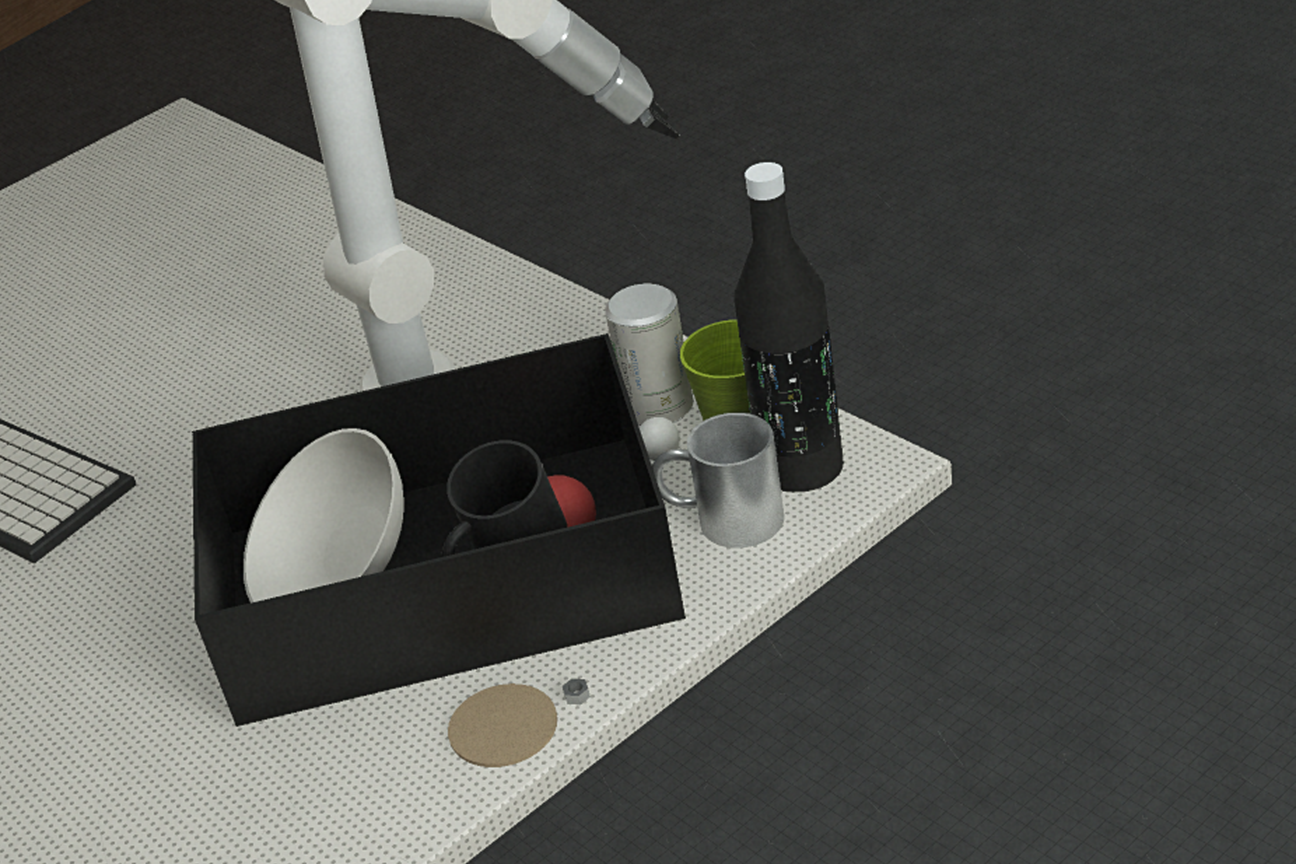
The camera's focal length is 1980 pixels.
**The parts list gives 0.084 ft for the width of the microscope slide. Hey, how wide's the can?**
0.2 ft

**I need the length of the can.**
0.4 ft

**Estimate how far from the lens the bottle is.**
5.4 ft

